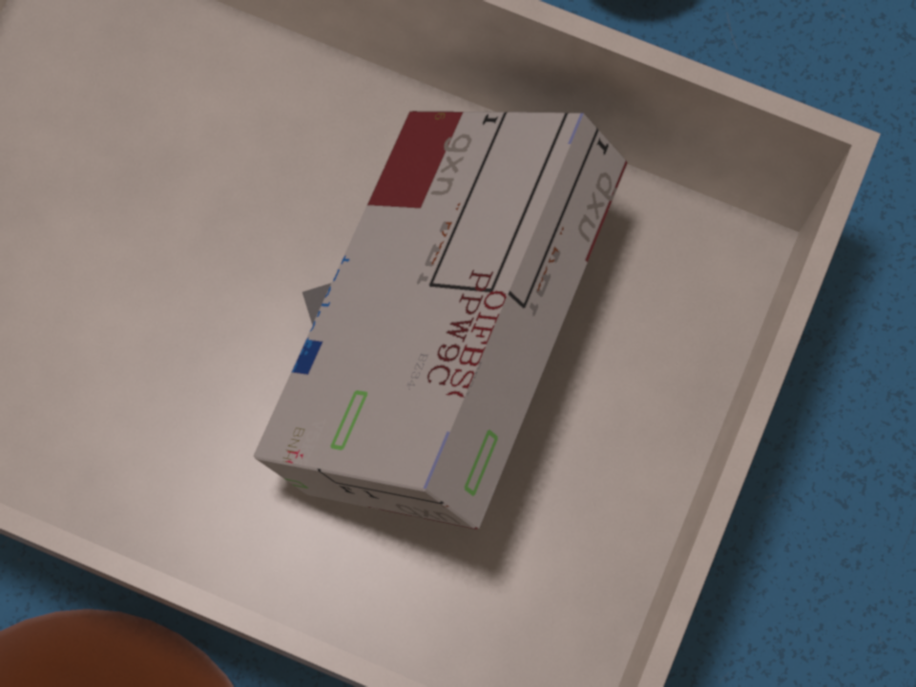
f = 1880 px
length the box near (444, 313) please 6.6 in
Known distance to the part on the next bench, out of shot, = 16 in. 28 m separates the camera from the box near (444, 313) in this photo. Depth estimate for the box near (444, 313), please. It looks closer to 28.2 in, so I'd double-check that 28 m.
